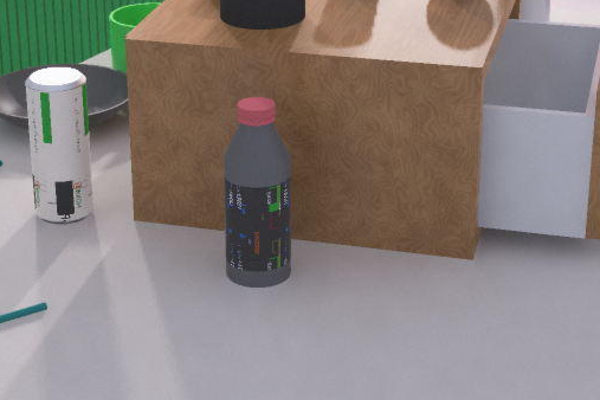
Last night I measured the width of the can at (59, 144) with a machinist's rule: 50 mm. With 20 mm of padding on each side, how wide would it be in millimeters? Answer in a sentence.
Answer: Going by the figure you gave, it's 90 mm.
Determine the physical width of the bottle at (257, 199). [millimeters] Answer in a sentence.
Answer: The width across the bottle at (257, 199) works out to 51 mm.
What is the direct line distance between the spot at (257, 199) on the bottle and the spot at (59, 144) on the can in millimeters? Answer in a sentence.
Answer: The segment joining the spot at (257, 199) on the bottle and the spot at (59, 144) on the can has a length of 201 mm.
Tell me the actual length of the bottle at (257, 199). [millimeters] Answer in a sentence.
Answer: The true length of the bottle at (257, 199), not its pixel size, is 151 mm.
